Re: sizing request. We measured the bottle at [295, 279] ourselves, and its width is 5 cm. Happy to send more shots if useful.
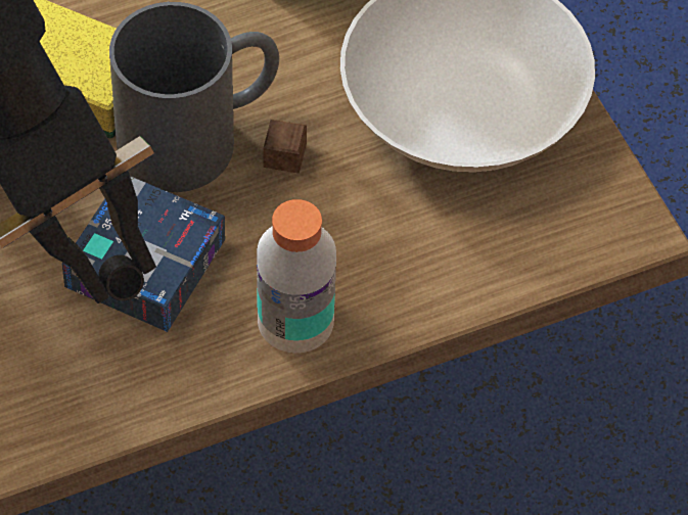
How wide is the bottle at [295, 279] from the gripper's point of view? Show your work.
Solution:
Physical span: about 5.0 cm (as stated)
No estimate is needed, so the answer is 5.0 cm.
